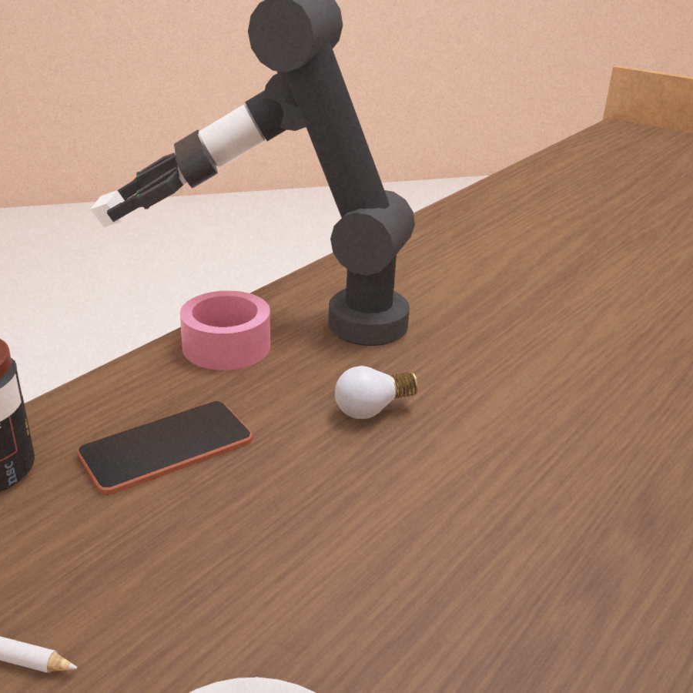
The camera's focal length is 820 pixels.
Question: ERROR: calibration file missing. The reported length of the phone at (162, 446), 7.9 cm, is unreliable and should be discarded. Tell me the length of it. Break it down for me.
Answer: Depth ≈ 80.0 cm
Opposite edges: (87, 472), (241, 421)
Size in the image = √((241 − 87)² + (472 − 421)²) = 162 px
Actual size = depth × size in the image ÷ focal length = 80.0 × 162 ÷ 820 = 15.8 cm
